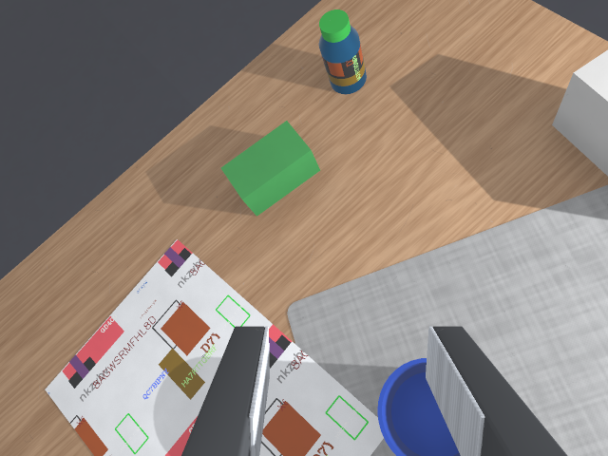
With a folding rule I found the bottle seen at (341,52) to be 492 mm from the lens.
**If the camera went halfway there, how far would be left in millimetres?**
246

